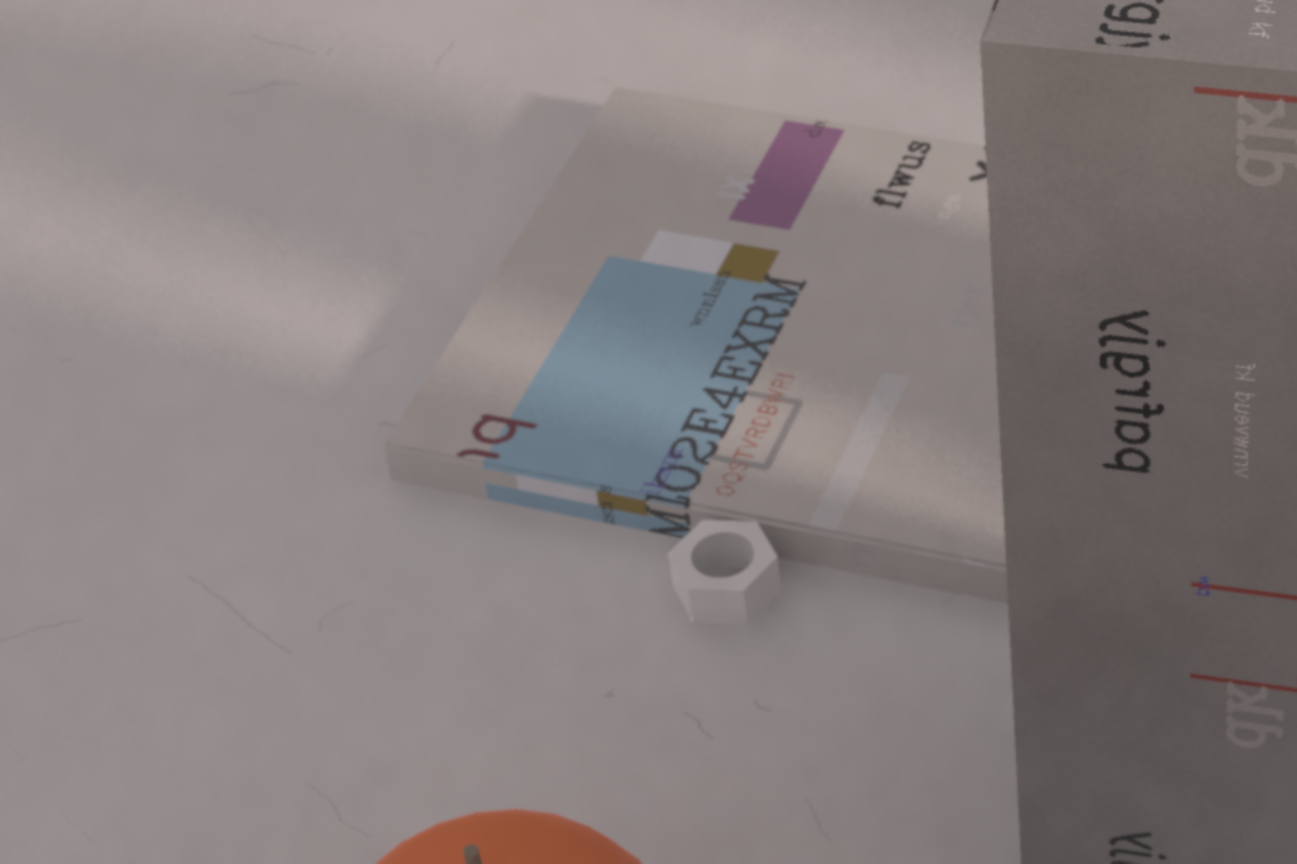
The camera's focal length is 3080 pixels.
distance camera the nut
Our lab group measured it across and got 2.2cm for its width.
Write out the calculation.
Actual size = 2.2 cm (given)
Edges: (671, 572), (778, 572)
Apparent size = 778 - 671 = 107 px
Distance from the camera = focal length · actual size / apparent size = 3080 · 2.2 / 107 = 63.3 cm
